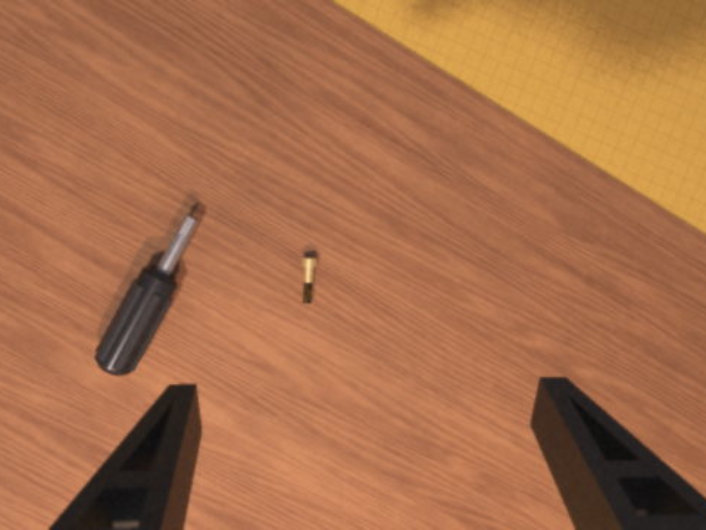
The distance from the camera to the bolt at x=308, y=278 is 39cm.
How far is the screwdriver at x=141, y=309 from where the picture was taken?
36.2cm

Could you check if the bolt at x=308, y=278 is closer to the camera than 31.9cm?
No

